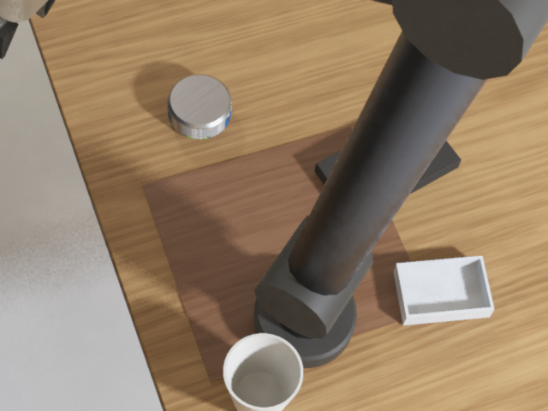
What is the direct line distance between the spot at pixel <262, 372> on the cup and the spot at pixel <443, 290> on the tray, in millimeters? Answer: 253 mm
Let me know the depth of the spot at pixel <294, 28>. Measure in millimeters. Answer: 1635 mm
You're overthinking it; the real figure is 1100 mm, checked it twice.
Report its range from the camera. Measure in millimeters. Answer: 1100 mm
